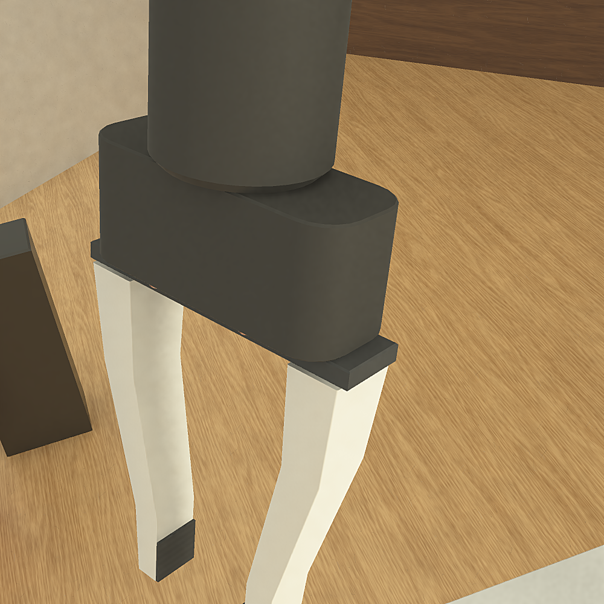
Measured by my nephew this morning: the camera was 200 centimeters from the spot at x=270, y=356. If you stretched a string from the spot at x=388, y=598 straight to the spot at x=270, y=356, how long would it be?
66.2 centimeters
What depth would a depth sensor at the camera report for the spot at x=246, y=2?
20.3 centimeters
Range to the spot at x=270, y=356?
200 centimeters
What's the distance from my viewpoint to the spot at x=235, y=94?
21.3 centimeters
